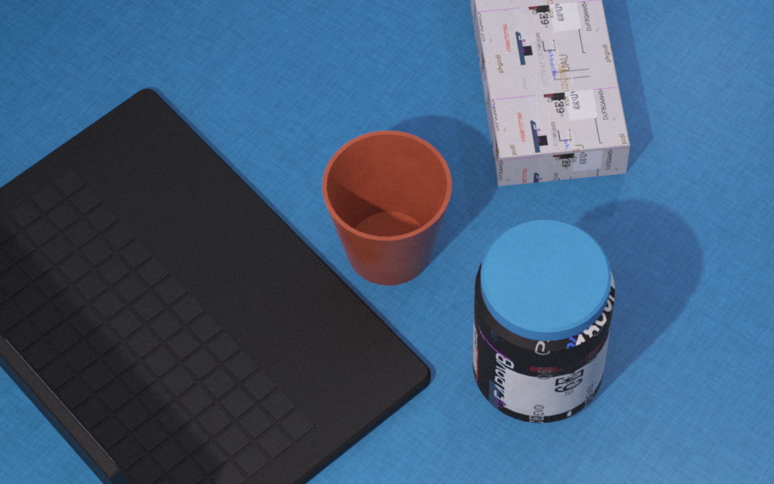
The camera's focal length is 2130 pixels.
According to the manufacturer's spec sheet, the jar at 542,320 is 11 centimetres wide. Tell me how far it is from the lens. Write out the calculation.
True size = 11.0 cm, as given
Opposite edges: (473, 319), (610, 322)
Apparent size = √((610 - 473)² + (322 - 319)²) = 137 px
Distance = focal length × true size / apparent size = 2130 × 11.0 / 137 = 171.0 cm
